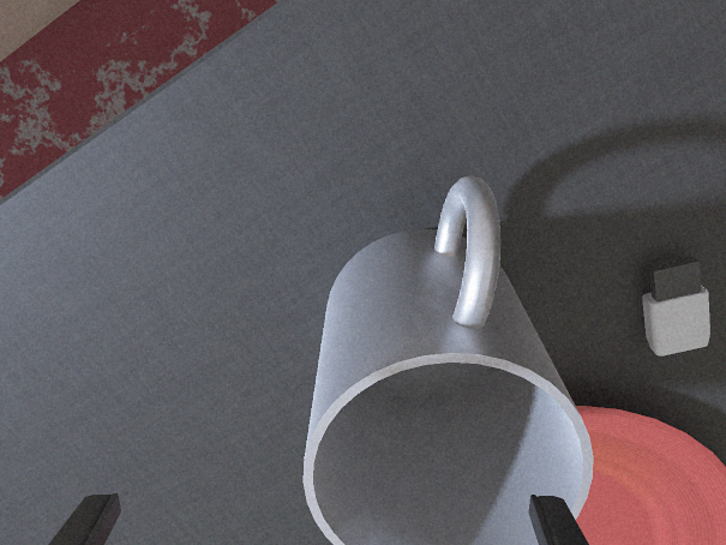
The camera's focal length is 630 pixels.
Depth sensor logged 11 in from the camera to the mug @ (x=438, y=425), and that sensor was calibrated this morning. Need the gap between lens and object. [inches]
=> 11 in
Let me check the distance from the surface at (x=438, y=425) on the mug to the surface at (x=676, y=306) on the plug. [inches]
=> roughly 4.6 in
